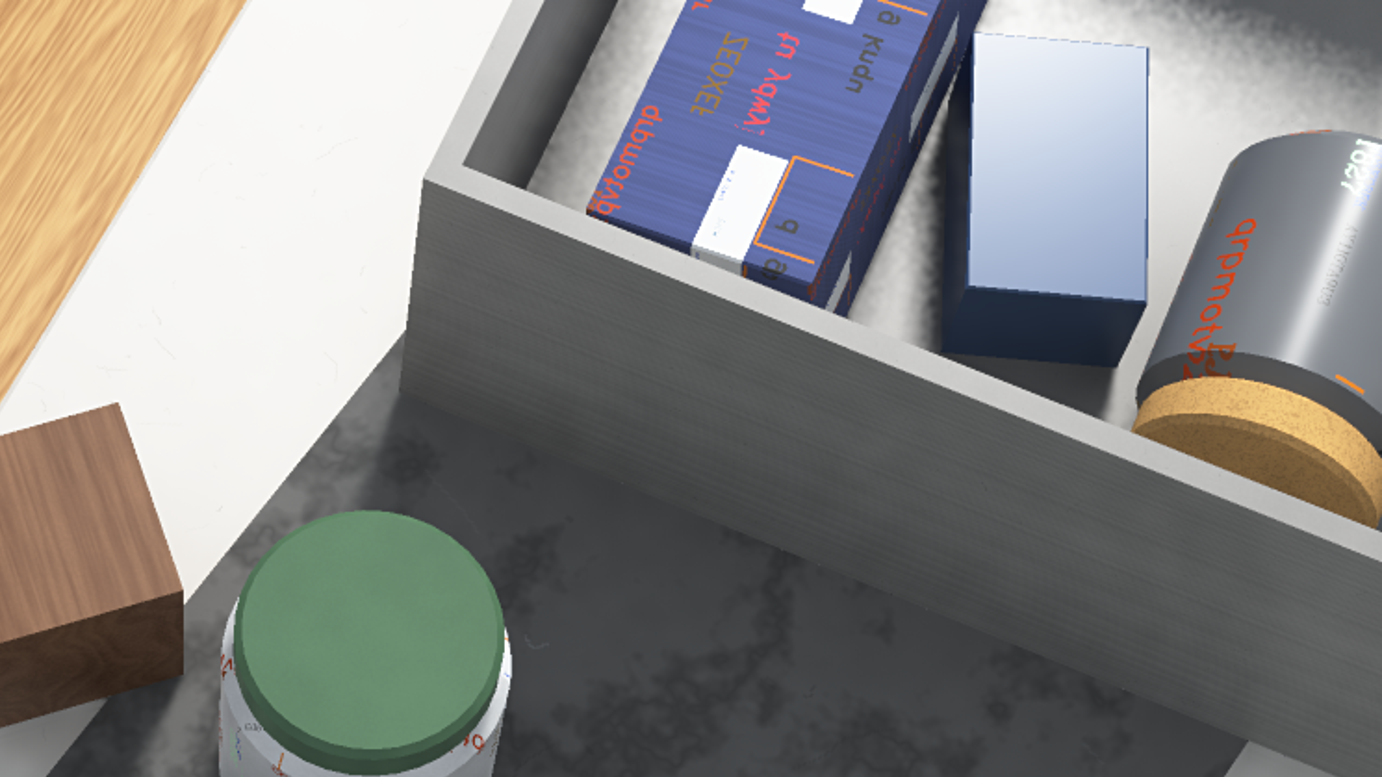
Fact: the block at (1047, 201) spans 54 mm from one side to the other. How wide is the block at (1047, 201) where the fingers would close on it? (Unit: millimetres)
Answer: 54 mm.
